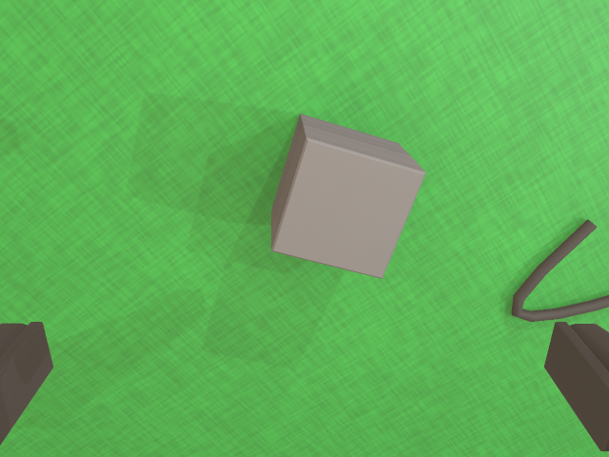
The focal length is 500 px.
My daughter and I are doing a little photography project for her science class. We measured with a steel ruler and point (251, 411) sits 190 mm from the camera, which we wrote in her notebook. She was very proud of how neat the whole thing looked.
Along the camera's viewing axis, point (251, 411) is 190 mm out.
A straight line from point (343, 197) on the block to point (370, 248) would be 16 mm long.
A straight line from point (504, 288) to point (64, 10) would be 159 mm long.
